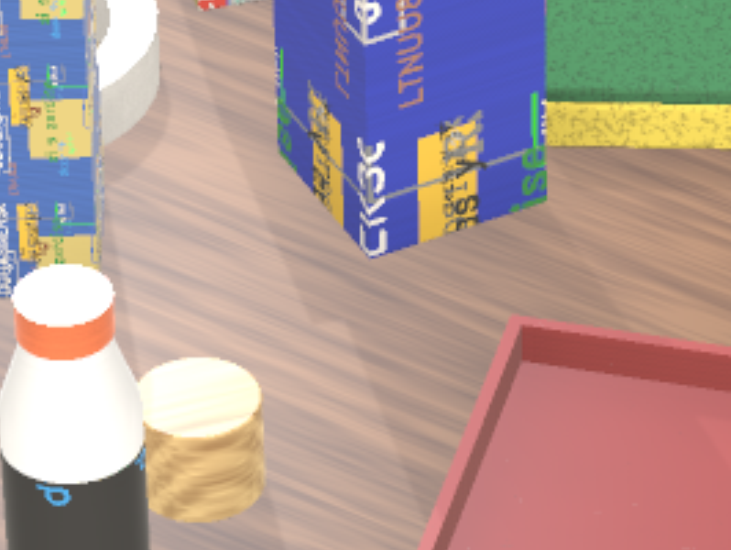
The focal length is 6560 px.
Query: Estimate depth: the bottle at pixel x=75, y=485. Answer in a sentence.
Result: The bottle at pixel x=75, y=485 has a depth from the camera of 196 centimetres.
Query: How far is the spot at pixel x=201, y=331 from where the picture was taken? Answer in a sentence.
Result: The spot at pixel x=201, y=331 is at a depth of 215 centimetres.
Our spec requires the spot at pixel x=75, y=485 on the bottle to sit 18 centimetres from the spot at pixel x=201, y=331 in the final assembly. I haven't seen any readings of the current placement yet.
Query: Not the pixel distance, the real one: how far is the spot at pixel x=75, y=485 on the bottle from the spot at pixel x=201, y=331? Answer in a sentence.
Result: A string stretched from the spot at pixel x=75, y=485 on the bottle to the spot at pixel x=201, y=331 would measure 19 centimetres.
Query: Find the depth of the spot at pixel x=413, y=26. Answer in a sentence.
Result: The range from the camera to the spot at pixel x=413, y=26 is 213 centimetres.
